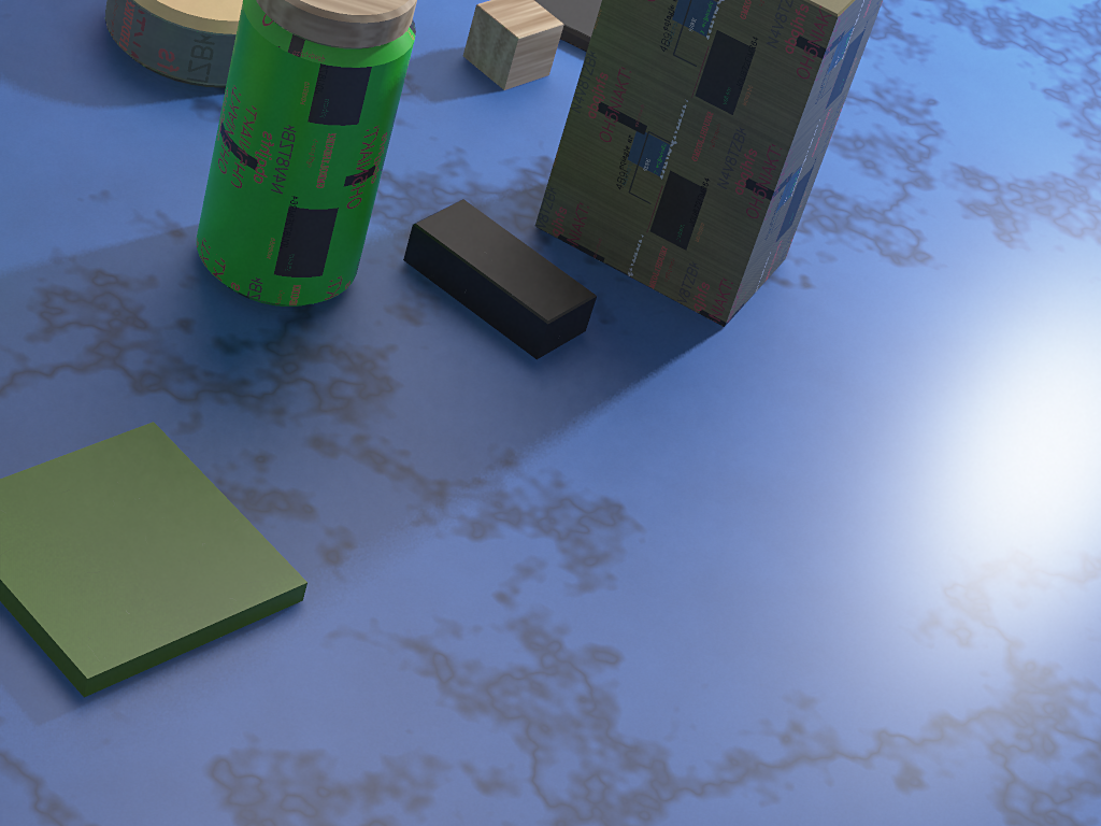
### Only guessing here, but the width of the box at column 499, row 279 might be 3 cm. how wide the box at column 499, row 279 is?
around 3.6 cm

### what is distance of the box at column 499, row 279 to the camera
around 108.2 cm

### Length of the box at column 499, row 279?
around 7.9 cm

